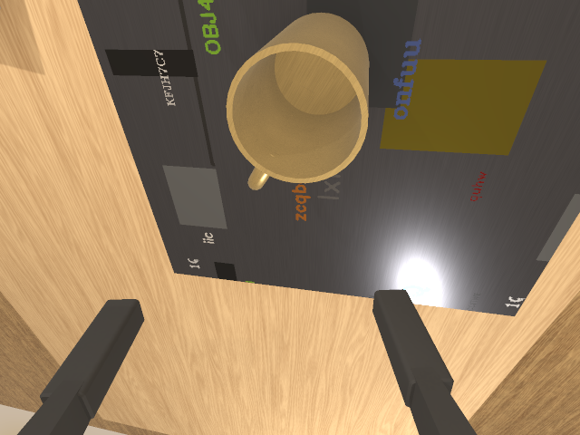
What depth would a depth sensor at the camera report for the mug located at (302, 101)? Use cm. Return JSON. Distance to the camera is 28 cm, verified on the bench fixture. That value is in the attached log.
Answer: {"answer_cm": 28}
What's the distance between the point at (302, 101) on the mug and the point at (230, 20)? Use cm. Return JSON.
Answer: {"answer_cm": 8.2}
